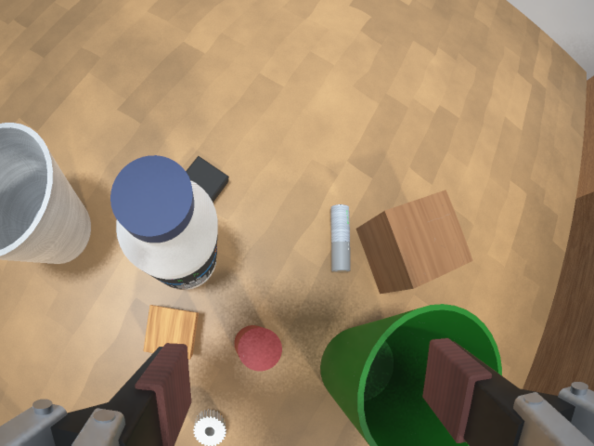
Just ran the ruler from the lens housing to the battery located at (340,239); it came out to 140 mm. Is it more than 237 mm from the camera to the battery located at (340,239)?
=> Nope.
